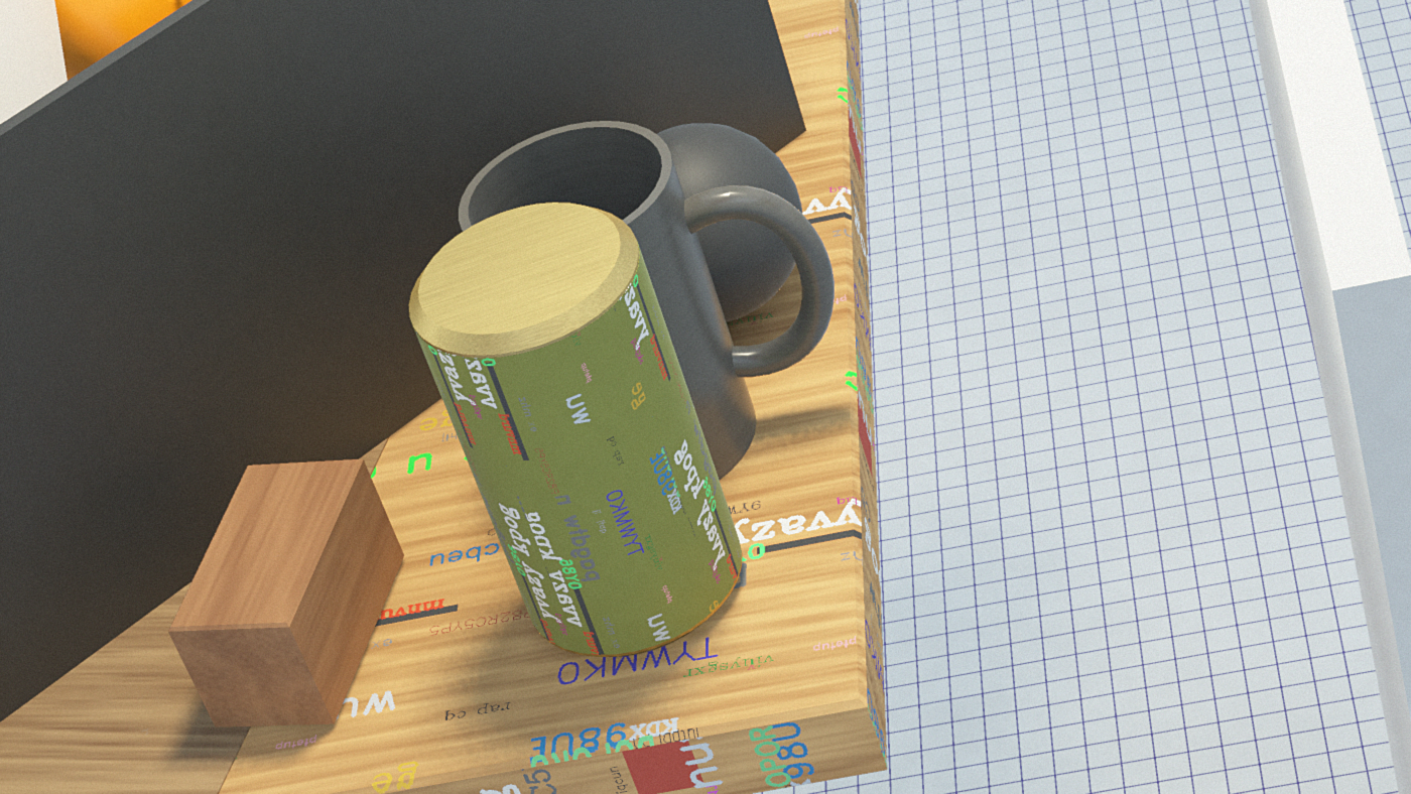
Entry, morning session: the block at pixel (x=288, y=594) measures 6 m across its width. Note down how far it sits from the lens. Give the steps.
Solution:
6 m can't be right, so I'll go by the picture.
Physical span: about 5.5 cm
Opposite edges: (204, 557), (373, 628)
Span in the image = sqrt((373 - 204)^2 + (628 - 557)^2) = 183 px
Focal length: about 3280 px
Distance = focal length * physical span / span in the image = 3280 * 5.5 / 183 = 98.6 cm
